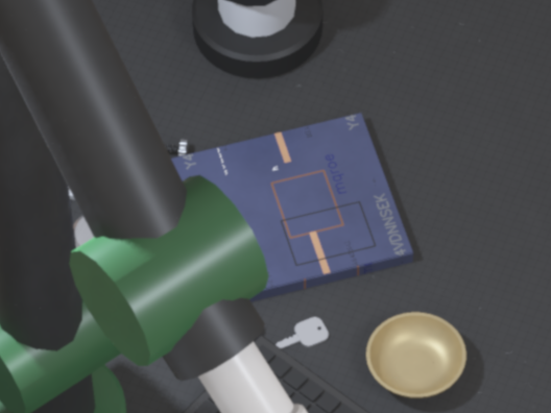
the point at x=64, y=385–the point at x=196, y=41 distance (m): 0.49
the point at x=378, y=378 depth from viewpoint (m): 2.8
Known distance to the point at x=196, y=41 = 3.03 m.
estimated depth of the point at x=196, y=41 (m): 3.03
